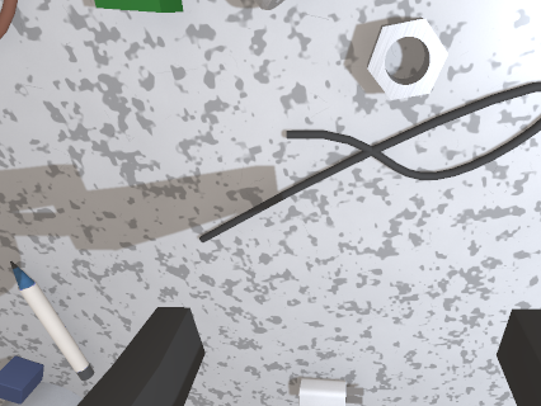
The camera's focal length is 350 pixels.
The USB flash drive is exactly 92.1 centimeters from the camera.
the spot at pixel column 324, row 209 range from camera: 22.1 centimeters
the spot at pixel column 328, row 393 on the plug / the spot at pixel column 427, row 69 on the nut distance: 26.4 centimeters
